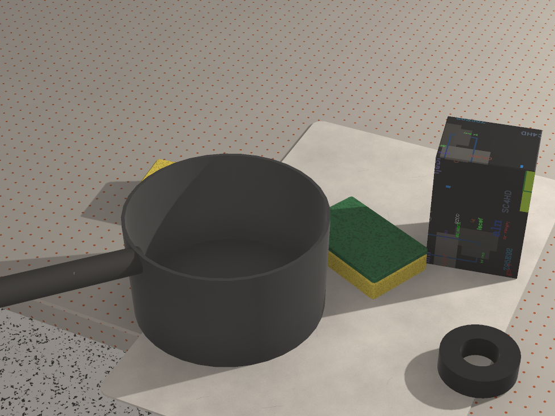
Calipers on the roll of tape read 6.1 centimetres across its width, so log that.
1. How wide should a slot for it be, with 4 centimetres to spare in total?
10.1 centimetres.
